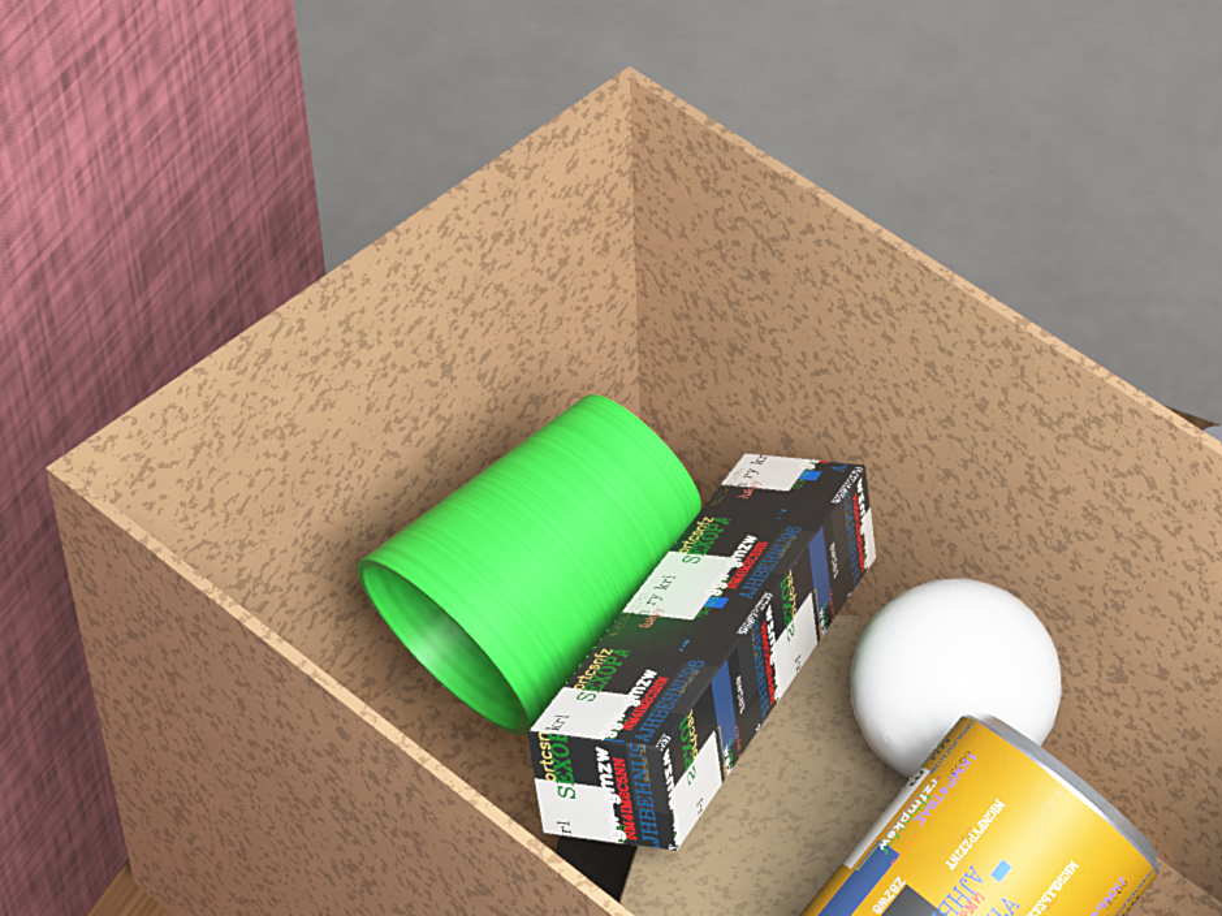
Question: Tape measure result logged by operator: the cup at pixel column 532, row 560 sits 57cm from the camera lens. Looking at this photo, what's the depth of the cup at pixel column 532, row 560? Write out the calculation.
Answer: Distance ≈ 57.0 cm, as given
No estimate is needed, so the answer is 57.0 cm.
